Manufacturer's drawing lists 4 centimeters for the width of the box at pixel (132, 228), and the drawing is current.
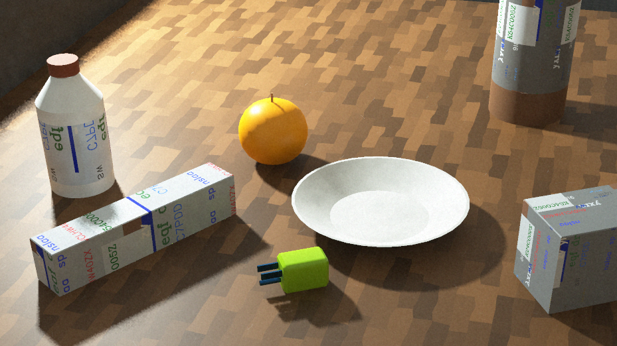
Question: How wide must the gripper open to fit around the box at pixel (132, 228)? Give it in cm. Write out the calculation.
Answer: Real size = 4.0 cm, as given
So the width is 4.0 cm.
